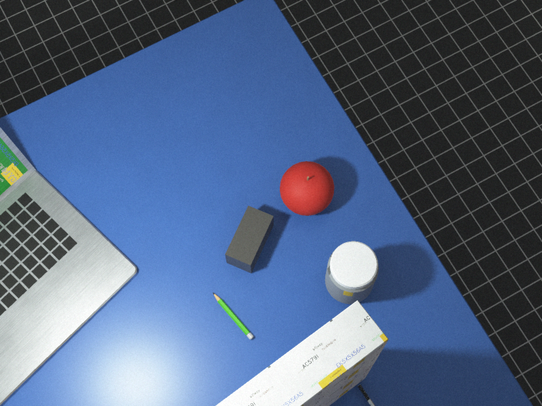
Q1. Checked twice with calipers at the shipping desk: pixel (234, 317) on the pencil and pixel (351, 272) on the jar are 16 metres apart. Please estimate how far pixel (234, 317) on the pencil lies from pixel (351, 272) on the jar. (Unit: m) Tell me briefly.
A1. About 0.19 metres, going by the photo. Is 16 metres a typo?

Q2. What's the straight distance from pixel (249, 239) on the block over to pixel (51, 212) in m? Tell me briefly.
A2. Roughly 0.29 metres in a straight line.

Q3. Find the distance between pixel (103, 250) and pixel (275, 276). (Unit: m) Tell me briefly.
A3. About 0.25 metres apart.

